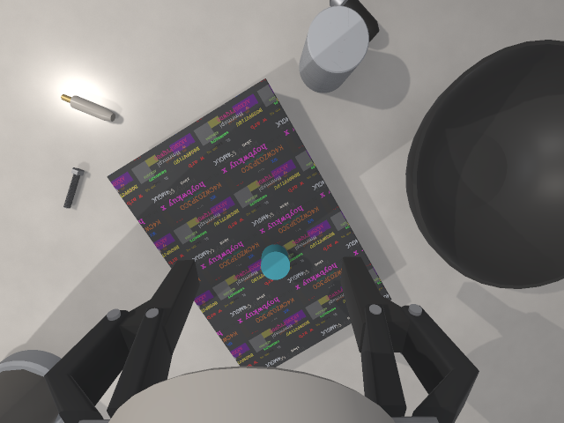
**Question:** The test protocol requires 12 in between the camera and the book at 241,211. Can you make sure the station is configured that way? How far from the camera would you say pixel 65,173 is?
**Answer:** Pixel 65,173 sits about 10.6 in away.

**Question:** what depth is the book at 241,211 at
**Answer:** I'd estimate 9.7 in.

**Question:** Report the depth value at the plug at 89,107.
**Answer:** It's roughly 9.9 in from the lens.

